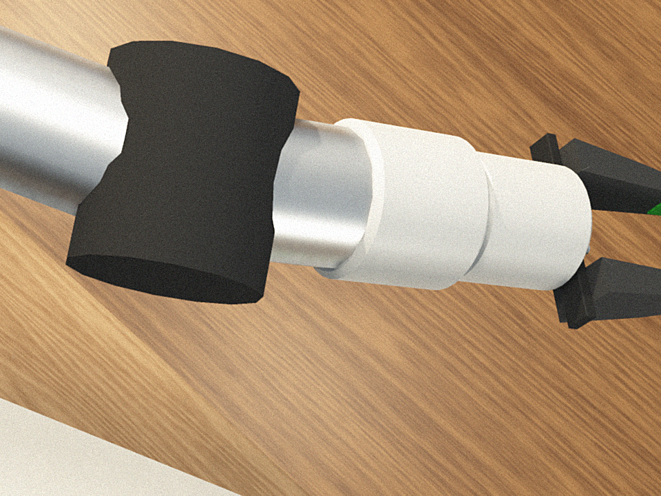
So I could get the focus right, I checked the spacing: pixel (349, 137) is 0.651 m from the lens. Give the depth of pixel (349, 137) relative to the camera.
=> 0.651 m
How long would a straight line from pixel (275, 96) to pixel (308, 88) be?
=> 1.237 m
